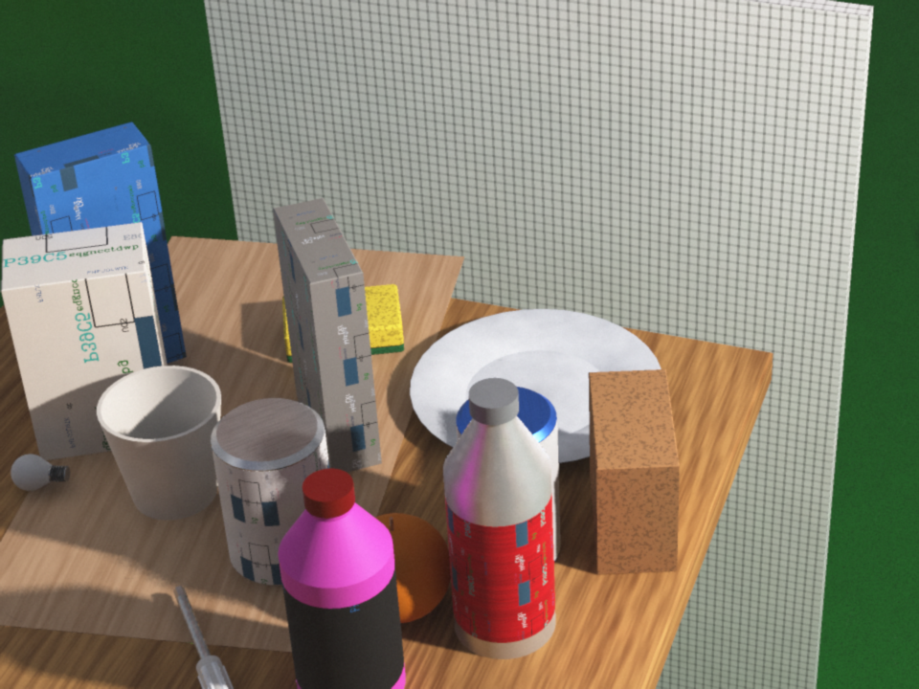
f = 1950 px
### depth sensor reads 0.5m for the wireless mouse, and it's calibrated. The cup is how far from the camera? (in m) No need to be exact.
Around 1.3m

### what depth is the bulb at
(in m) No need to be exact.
Around 1.4m

